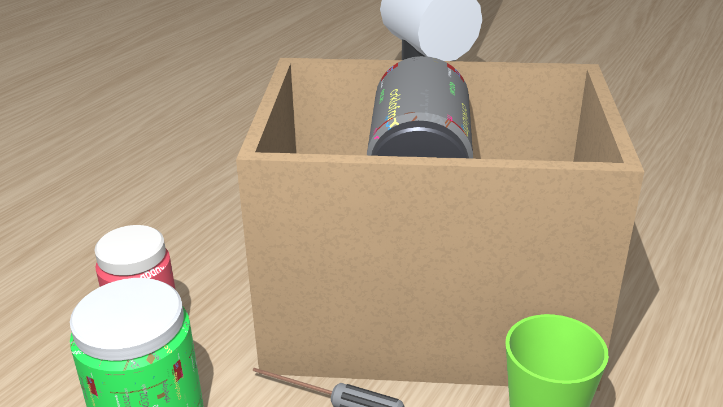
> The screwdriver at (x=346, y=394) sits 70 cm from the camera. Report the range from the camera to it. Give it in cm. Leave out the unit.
70
